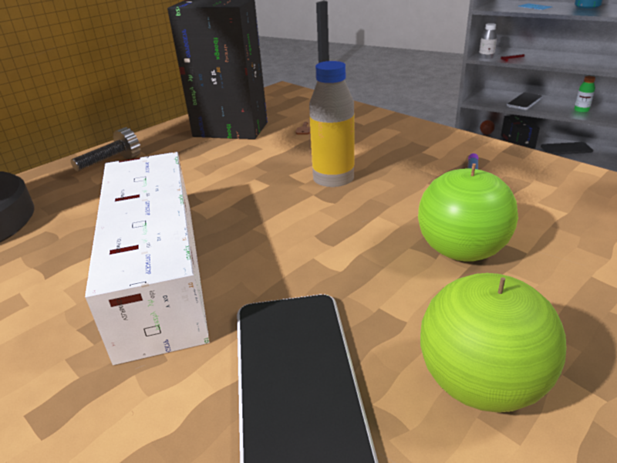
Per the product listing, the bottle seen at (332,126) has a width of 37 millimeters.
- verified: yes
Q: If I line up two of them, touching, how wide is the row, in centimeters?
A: 7.4 cm.
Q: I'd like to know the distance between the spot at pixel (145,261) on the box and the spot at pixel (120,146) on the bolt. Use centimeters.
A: About 26.9 cm.
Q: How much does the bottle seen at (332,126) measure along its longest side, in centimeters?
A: About 10.7 cm.
